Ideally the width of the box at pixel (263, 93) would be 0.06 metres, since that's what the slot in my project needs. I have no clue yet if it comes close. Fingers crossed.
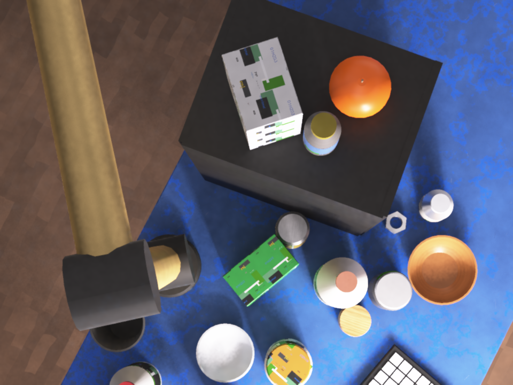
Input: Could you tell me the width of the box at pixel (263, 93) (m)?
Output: That'd be about 0.07 metres.
